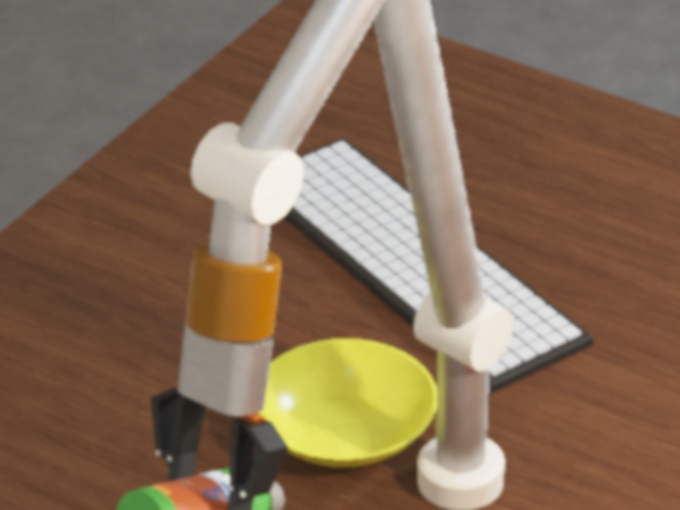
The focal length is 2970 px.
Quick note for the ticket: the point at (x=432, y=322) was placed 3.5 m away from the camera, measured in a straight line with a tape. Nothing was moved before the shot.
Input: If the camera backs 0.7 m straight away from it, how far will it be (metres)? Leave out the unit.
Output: 4.2
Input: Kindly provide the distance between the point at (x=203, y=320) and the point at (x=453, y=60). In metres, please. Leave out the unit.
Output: 1.38
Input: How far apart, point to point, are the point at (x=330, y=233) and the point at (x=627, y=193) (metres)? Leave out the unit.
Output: 0.43
